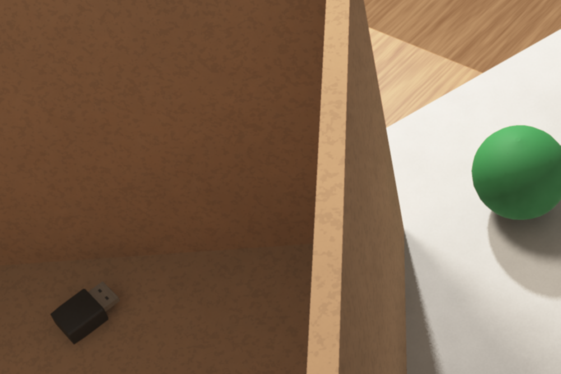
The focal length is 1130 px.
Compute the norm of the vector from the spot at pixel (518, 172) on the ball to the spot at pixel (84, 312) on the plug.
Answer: 20.6 cm
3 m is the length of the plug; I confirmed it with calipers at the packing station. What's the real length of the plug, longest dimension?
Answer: Roughly 3 cm. The 3 m figure must have the wrong number or unit.
